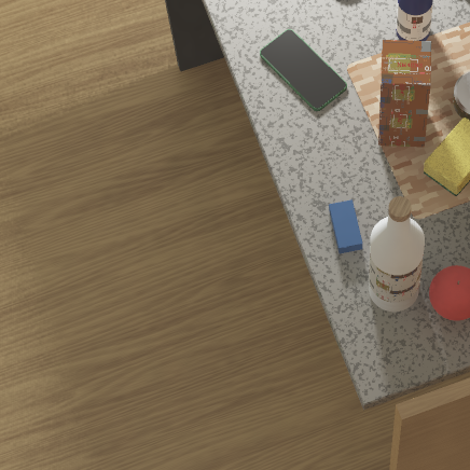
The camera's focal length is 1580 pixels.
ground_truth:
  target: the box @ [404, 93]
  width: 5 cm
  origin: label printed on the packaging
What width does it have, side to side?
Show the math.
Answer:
Actual span ~ 5.0 cm (as stated)
So the width is 5.0 cm.
